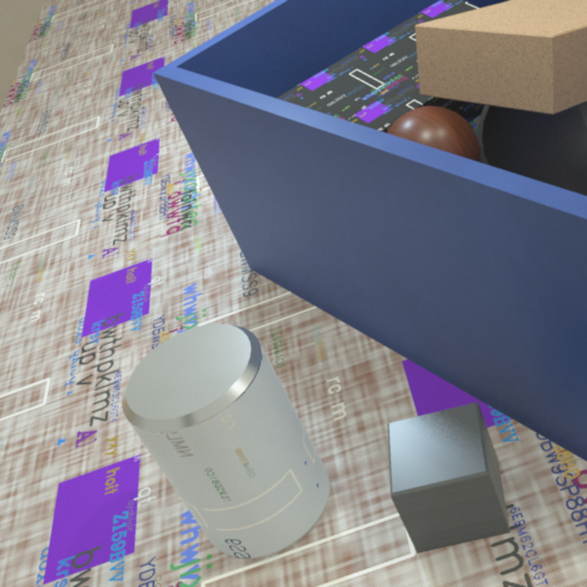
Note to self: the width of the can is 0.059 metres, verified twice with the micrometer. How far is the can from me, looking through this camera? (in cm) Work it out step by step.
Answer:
Physical size ≈ 5.9 cm, as given
Endpoints: (169, 482), (290, 401)
Size in pixels = √((290 - 169)² + (482 - 401)²) = 146 px
Focal length ≈ 940 px
Distance = focal length · physical size / size in pixels = 940 · 5.9 / 146 = 38.0 cm
